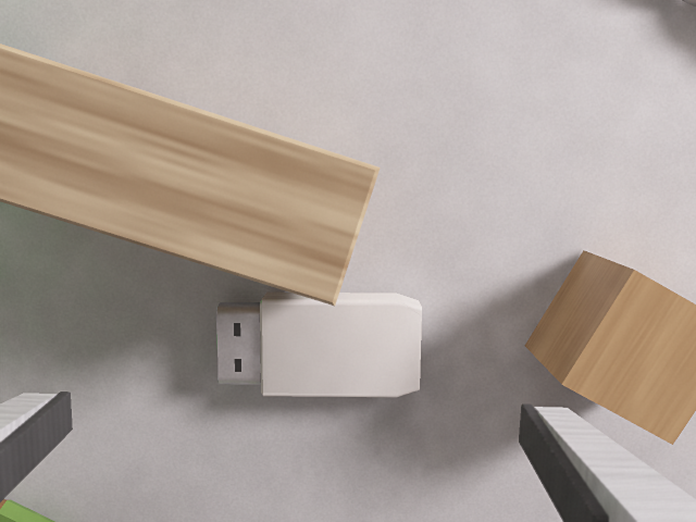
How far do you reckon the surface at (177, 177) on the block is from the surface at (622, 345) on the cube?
0.11 m
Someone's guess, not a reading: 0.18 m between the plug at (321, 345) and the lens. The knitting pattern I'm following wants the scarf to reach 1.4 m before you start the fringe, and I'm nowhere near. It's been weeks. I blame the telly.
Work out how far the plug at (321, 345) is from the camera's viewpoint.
0.17 m
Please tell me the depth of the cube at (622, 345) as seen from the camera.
0.14 m
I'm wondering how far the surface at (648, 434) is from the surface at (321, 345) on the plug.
0.1 m
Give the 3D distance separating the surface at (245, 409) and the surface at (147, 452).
0.03 m
